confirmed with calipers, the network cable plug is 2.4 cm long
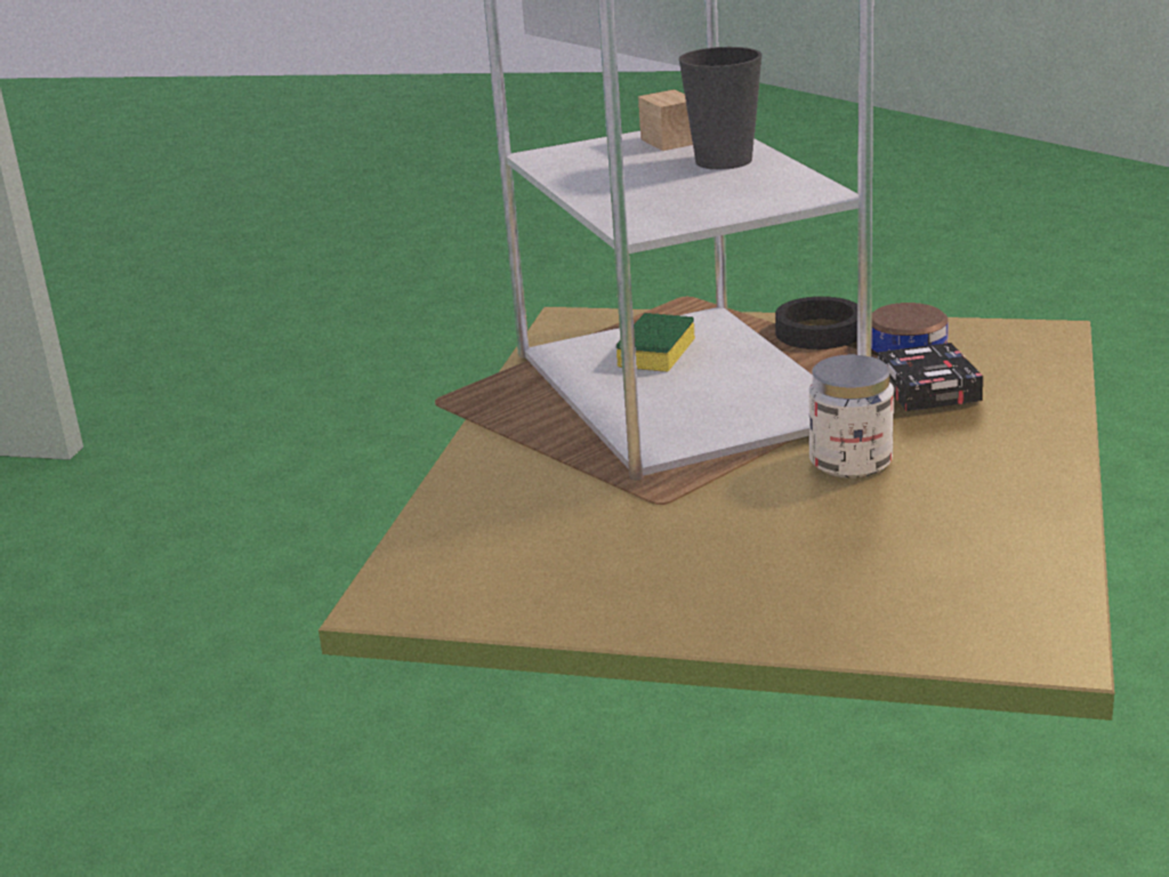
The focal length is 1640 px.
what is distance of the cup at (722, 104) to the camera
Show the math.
True size ≈ 12.6 cm
Opposite edges: (720, 47), (720, 169)
Size in pixels = 169 - 47 = 122 px
Depth = focal length · true size / size in pixels = 1640 · 12.6 / 122 = 169.4 cm
